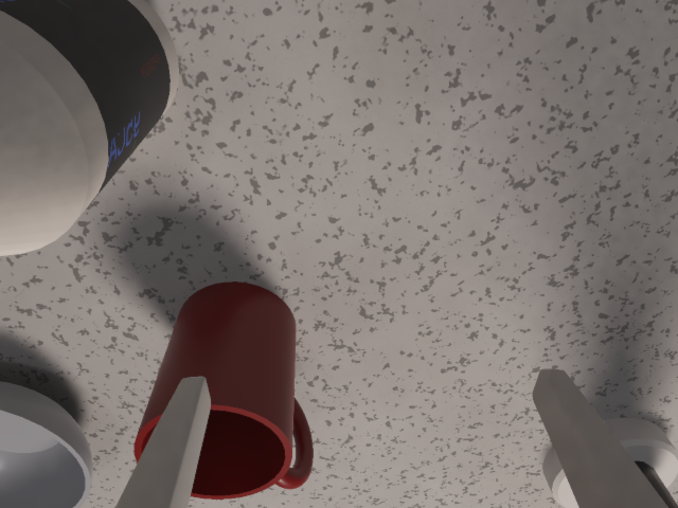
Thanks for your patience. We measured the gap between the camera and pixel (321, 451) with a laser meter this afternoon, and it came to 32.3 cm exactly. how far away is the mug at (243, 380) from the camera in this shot 19.2 cm
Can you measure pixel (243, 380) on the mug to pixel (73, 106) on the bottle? 12.2 cm
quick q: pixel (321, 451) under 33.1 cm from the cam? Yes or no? yes
